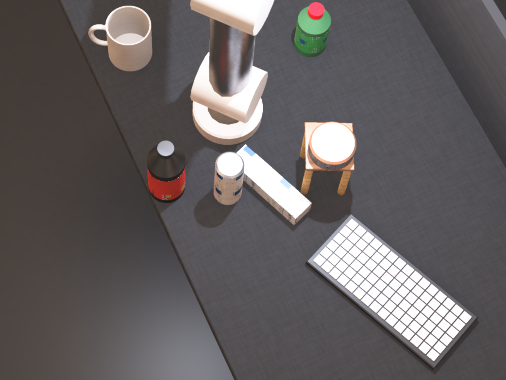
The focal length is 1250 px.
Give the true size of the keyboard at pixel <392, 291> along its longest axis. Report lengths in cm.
about 30 centimetres
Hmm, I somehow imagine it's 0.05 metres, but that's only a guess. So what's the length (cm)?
about 30 centimetres
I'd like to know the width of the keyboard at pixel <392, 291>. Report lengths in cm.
about 13 centimetres
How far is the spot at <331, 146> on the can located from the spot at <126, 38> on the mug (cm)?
about 51 centimetres
